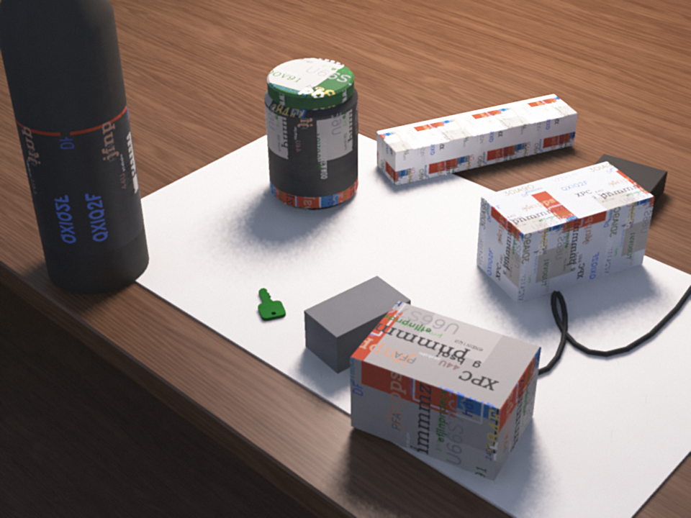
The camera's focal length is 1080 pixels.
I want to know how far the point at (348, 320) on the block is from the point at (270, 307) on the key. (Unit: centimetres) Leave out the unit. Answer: 9.3
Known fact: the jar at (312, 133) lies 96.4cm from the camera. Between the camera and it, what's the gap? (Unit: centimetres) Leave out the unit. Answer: 96.4
